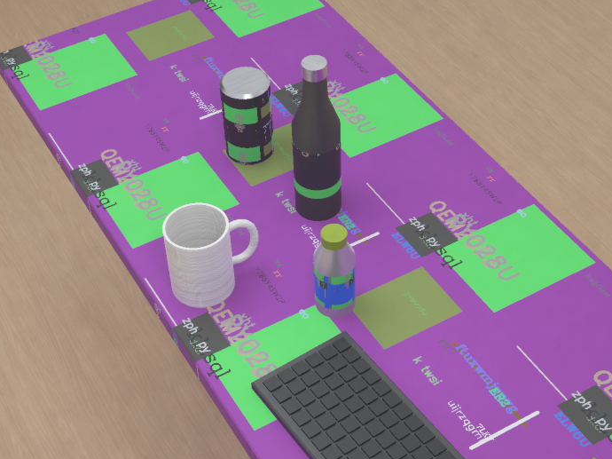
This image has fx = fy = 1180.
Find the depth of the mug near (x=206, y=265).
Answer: Somewhere near 137cm.
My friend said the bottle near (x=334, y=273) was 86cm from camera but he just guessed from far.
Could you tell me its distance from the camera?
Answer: 134cm, roughly.
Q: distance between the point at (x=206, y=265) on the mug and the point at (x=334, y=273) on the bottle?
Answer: I'd say 15cm.
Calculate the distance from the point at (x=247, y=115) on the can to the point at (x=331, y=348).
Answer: Around 35cm.
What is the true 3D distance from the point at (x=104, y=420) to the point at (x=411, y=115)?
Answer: approx 91cm
